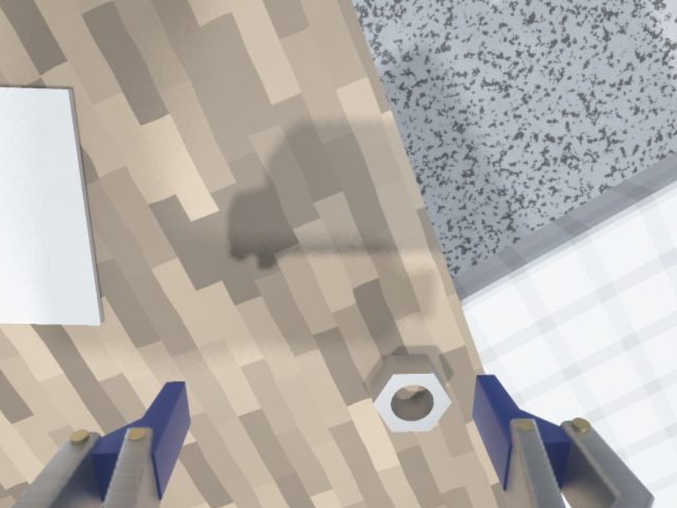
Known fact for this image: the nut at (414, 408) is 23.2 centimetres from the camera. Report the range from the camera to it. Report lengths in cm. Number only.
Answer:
23.2
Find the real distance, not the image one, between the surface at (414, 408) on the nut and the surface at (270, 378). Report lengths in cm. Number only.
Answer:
6.7
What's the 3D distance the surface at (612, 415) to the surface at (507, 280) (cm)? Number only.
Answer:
9.3
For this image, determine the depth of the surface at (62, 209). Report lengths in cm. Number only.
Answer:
20.2
